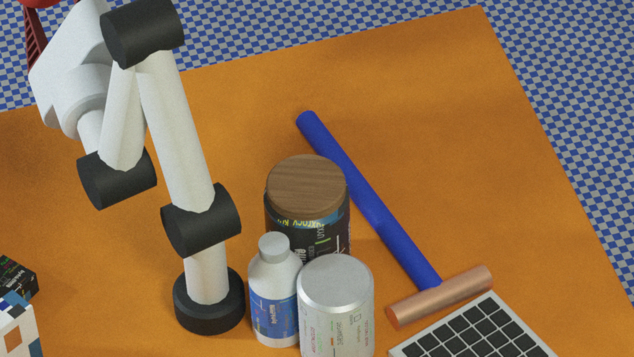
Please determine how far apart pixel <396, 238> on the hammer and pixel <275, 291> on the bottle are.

0.18 m.

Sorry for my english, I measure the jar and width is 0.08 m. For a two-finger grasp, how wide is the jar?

0.08 m.

